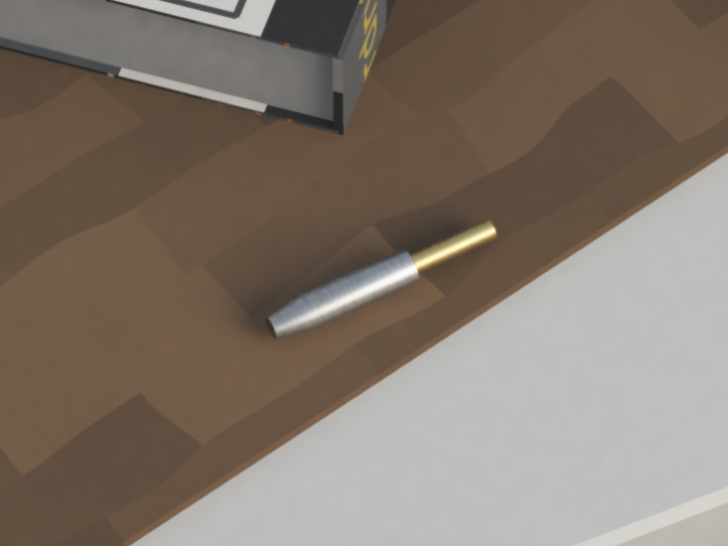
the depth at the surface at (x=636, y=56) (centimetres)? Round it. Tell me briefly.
Approximately 62 cm.
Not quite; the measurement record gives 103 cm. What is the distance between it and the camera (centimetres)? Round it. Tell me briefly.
Based on your figure, 103 cm.
